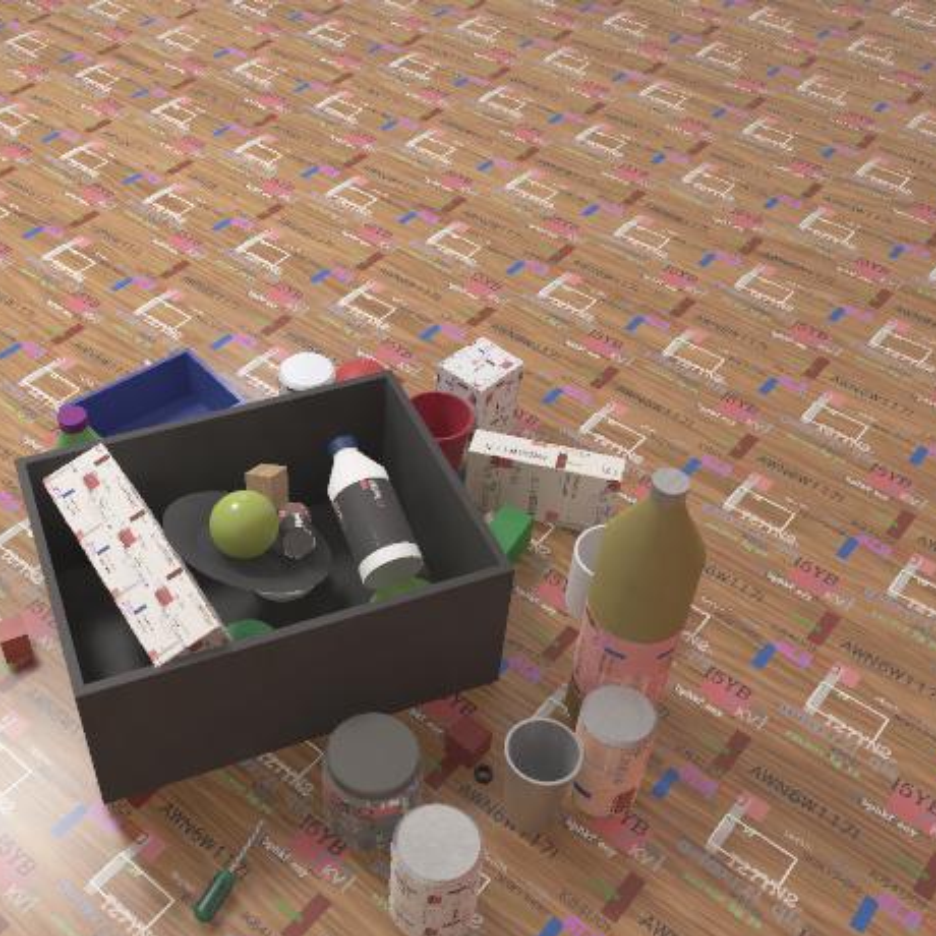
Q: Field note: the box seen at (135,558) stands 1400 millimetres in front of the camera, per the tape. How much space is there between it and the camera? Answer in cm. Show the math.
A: Distance from the camera = 140.0 cm (as stated)
There's nothing to calculate: the depth is 140.0 cm.
